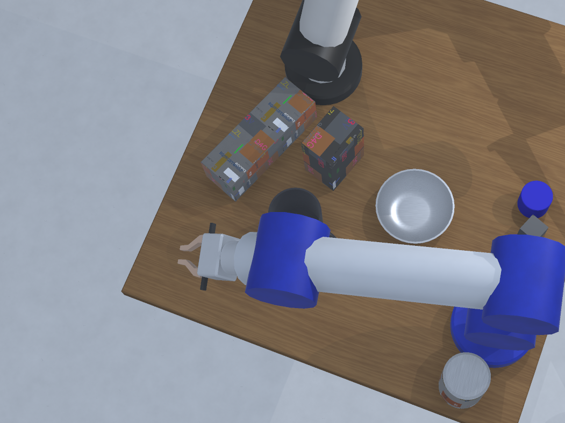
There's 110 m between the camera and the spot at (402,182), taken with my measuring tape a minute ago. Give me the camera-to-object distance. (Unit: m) About 1.84 m, going by the photo. Is 110 m a typo?
